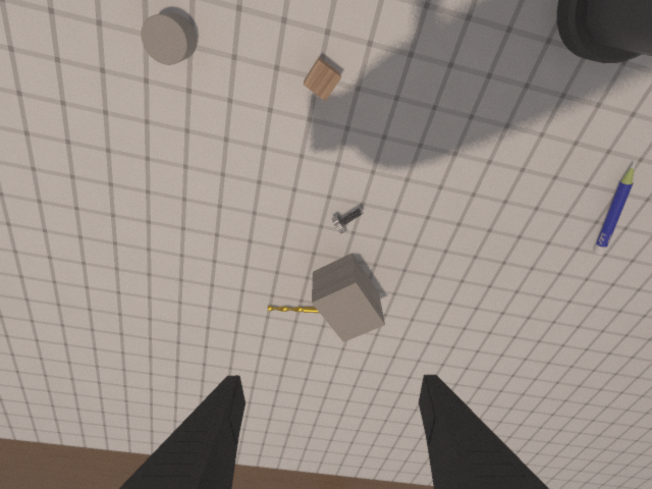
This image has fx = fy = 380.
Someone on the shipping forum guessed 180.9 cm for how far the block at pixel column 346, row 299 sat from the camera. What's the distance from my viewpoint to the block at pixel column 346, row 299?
The block at pixel column 346, row 299 sits about 38.4 cm away.
